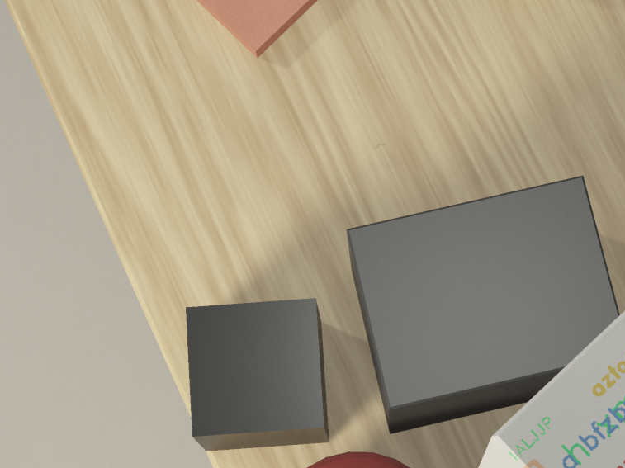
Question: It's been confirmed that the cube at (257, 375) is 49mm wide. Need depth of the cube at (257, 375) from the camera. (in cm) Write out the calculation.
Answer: Physical size ~ 4.9 cm (from the question)
Edge pixels: (189, 379), (324, 370)
Size in pixels = sqrt((324 - 189)**2 + (379 - 370)**2) = 135 px
Focal length ~ 1790 px
Distance from the camera = focal length * physical size / size in pixels = 1790 * 4.9 / 135 = 65.0 cm
